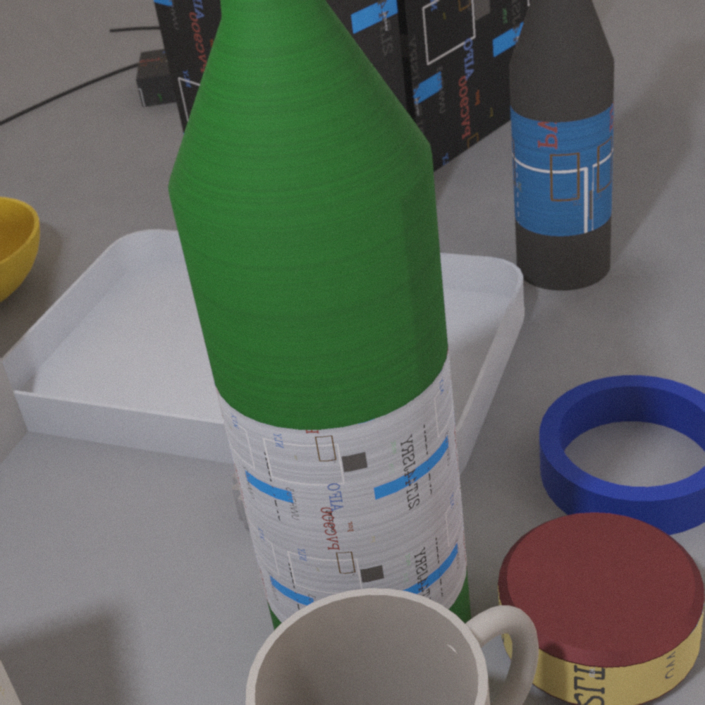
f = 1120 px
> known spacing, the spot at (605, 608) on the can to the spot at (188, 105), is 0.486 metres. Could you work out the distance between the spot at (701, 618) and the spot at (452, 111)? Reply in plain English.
From the spot at (701, 618) to the spot at (452, 111) it is 0.492 metres.
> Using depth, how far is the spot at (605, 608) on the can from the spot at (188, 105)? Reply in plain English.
Measured point to point, the spot at (605, 608) on the can and the spot at (188, 105) are 0.486 metres apart.
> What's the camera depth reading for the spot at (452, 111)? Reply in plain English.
Along the camera's viewing axis, the spot at (452, 111) is 0.849 metres out.
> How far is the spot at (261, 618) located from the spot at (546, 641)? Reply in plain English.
The distance from the spot at (261, 618) to the spot at (546, 641) is 0.14 metres.
